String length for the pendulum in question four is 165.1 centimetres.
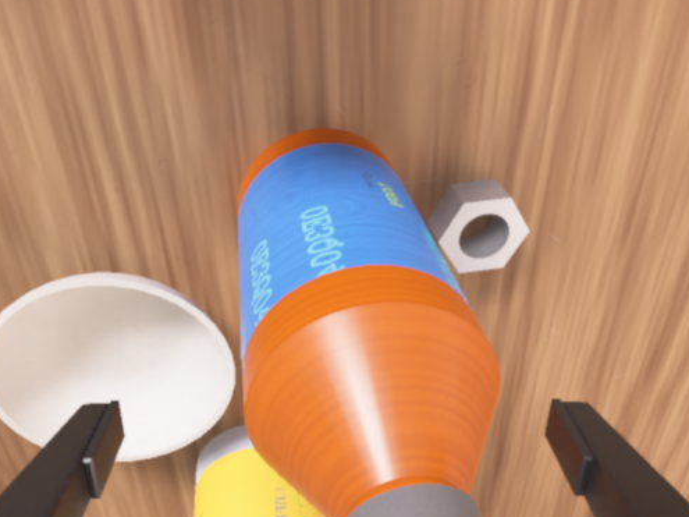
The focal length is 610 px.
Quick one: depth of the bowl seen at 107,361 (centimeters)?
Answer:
26.3 centimetres
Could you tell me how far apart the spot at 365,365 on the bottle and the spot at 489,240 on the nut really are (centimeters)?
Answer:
14.1 centimetres
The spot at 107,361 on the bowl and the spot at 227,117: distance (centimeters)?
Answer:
12.2 centimetres
